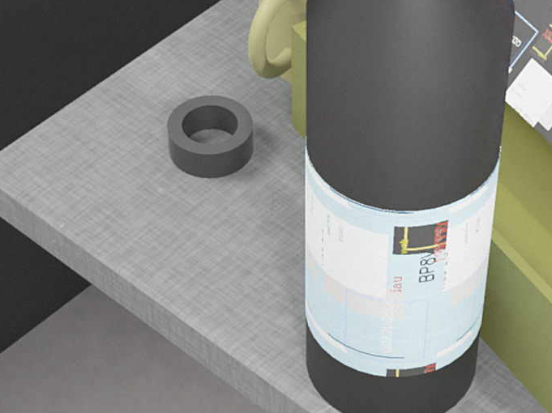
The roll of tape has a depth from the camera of 100.2 centimetres.
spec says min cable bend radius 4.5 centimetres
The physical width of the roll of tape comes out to 4.7 centimetres.
